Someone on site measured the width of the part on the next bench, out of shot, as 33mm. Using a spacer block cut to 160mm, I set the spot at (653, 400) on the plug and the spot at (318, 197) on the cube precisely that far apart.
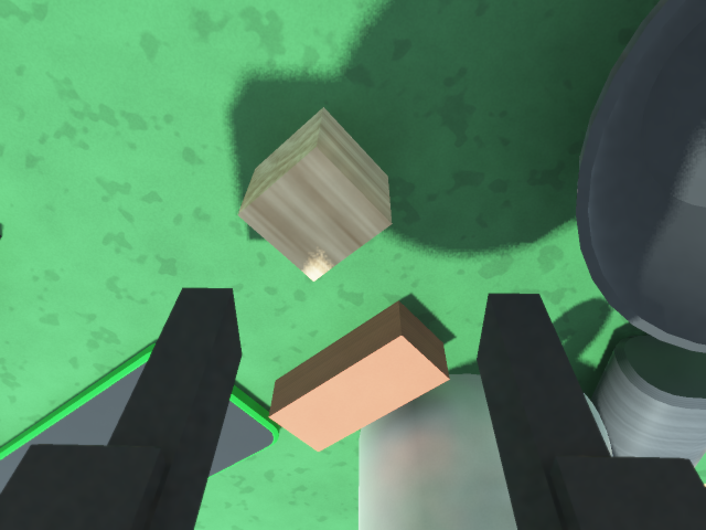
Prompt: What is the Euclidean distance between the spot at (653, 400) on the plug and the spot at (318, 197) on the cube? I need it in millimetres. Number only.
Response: 160

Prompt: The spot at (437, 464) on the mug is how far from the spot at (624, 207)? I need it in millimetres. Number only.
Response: 127

